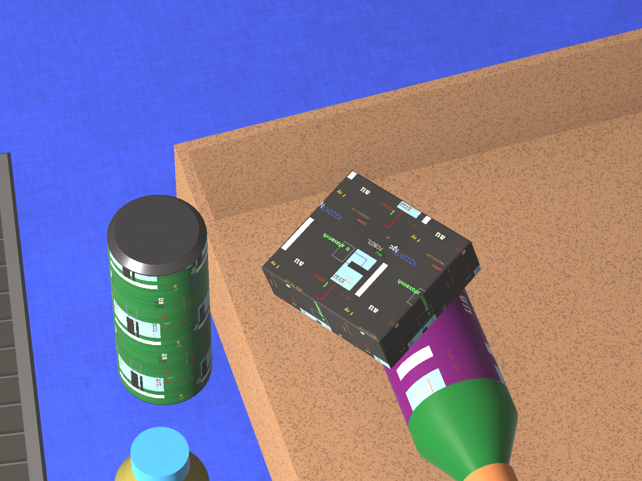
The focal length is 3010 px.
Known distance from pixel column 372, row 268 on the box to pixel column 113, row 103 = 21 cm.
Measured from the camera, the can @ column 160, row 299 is 132 cm away.
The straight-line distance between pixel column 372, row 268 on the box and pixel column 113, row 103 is 21 cm.
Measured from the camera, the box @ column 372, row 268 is 135 cm away.
